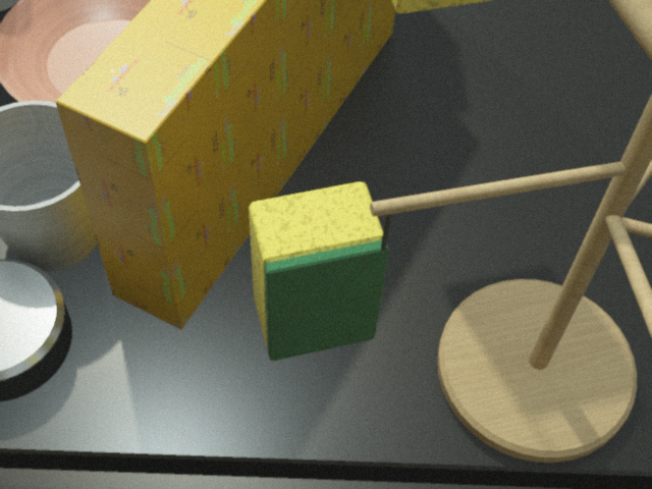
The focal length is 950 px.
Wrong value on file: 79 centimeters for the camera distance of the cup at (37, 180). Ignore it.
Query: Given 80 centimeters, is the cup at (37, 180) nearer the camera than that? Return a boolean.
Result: True
